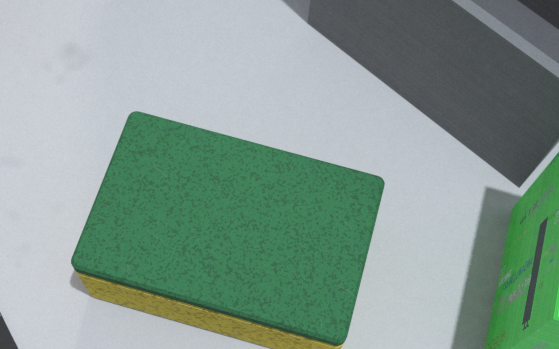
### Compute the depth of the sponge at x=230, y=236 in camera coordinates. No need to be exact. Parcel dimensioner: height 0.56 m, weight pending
0.26 m

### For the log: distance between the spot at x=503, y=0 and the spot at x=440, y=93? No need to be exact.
0.07 m

